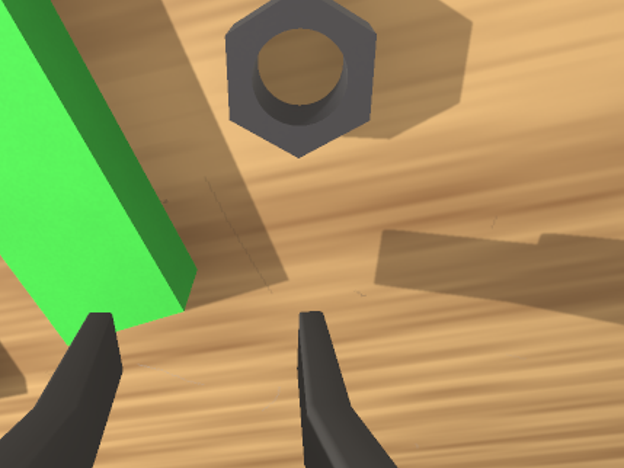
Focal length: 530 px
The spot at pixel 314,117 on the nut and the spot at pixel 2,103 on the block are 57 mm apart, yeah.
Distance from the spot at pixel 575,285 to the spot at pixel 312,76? approximately 81 mm
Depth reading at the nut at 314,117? approximately 102 mm
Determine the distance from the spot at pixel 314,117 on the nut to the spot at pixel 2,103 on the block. 57 mm
